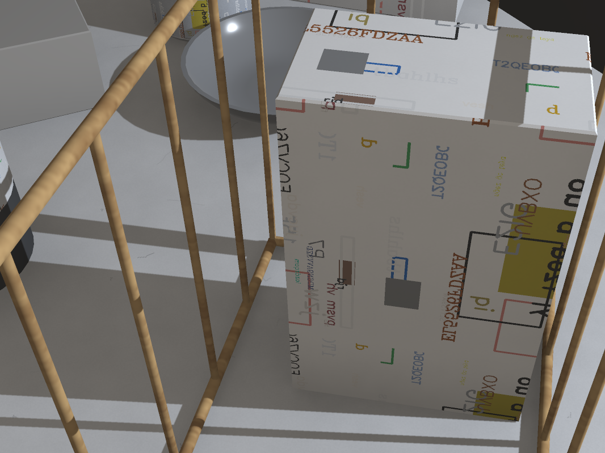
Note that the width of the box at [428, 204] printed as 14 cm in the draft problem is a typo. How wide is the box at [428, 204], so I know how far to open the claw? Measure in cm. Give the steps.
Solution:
Distance from the camera ≈ 27.6 cm
Edge pixels: (281, 201), (571, 230)
Apparent size = √((571 − 281)² + (230 − 201)²) = 291 px
Focal length ≈ 810 px
Actual size = distance from the camera × apparent size / focal length = 27.6 × 291 / 810 = 9.9 cm
